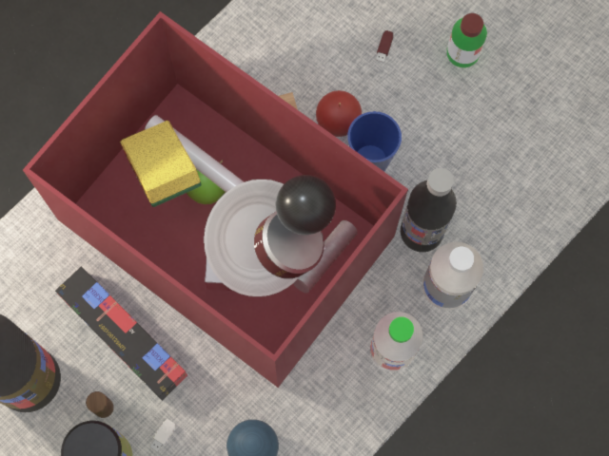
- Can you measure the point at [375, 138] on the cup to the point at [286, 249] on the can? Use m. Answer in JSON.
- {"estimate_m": 0.26}
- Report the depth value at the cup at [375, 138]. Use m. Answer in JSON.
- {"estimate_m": 1.68}
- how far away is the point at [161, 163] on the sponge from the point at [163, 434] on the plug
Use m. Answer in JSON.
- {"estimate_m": 0.35}
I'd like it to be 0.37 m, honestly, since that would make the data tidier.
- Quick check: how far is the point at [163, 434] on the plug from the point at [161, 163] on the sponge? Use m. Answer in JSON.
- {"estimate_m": 0.35}
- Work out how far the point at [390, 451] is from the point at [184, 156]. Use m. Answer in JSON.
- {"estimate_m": 0.95}
